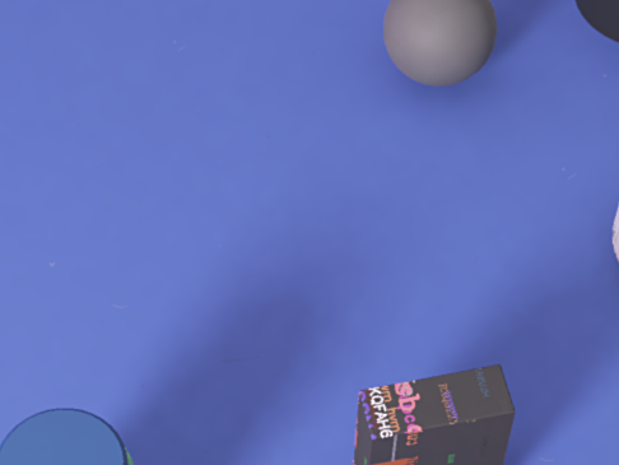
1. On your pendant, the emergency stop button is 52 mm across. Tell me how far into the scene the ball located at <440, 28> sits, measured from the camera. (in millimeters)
1037
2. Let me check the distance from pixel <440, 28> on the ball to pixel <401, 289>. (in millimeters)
152
